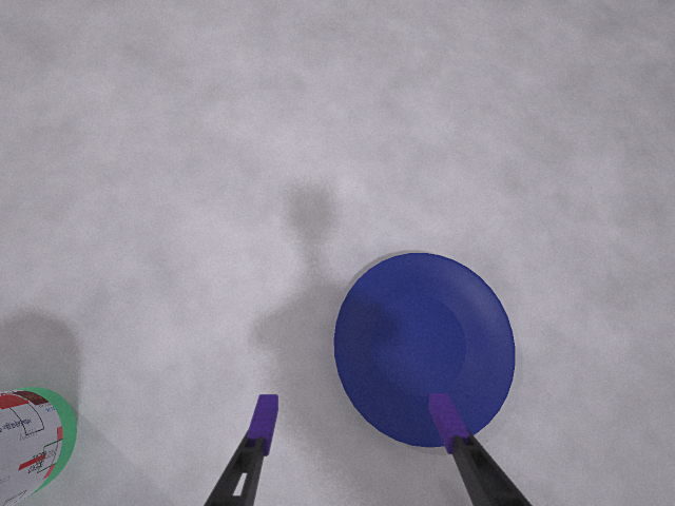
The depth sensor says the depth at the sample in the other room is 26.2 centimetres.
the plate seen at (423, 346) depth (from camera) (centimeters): 27.4
